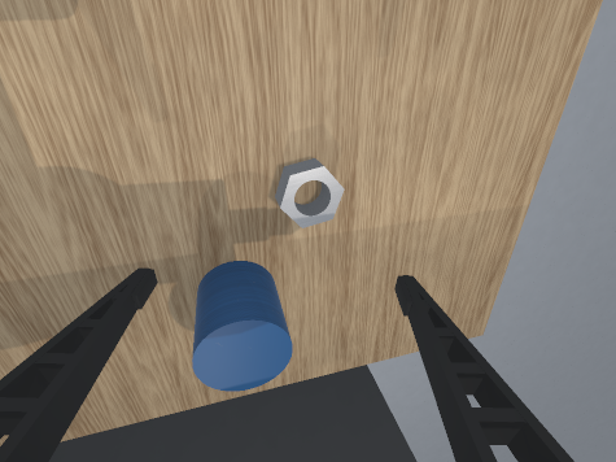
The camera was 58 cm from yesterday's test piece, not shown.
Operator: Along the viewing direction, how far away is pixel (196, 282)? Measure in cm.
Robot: Approximately 19 cm
